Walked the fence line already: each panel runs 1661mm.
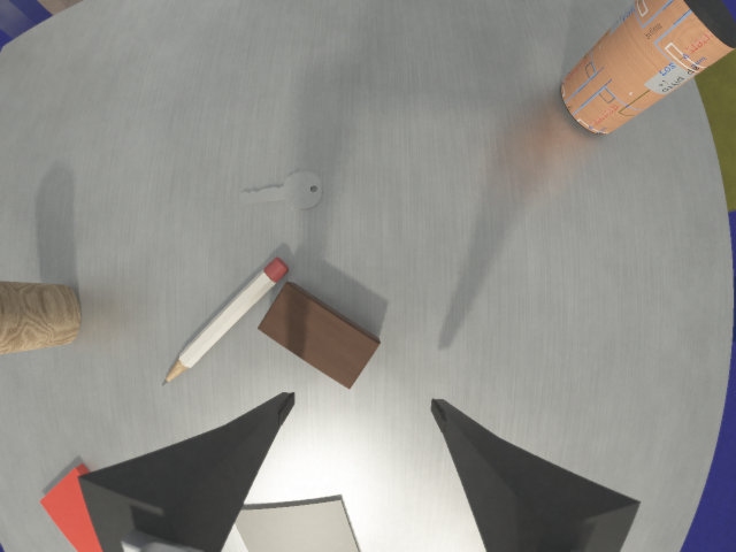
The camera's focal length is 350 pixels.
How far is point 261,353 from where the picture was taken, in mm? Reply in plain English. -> Its depth is about 193mm.
